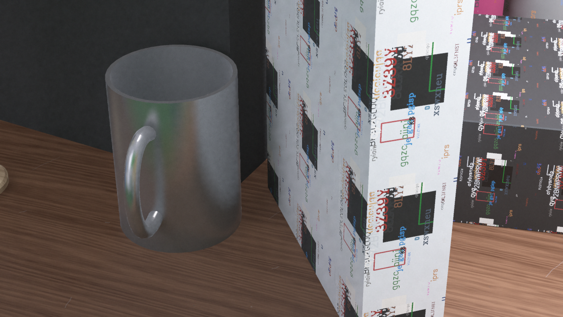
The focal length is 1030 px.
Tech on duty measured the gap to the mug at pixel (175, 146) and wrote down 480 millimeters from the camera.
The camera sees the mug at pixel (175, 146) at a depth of 480 millimeters.
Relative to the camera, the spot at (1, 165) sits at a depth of 574 millimeters.
